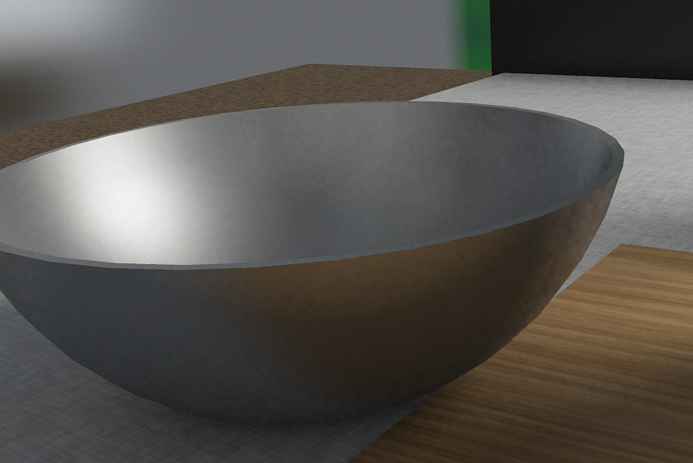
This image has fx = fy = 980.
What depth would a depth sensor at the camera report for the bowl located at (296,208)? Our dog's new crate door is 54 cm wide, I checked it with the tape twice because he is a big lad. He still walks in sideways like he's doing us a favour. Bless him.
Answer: 36 cm.
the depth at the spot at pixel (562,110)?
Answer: 65 cm.
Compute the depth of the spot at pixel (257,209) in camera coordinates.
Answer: 36 cm.
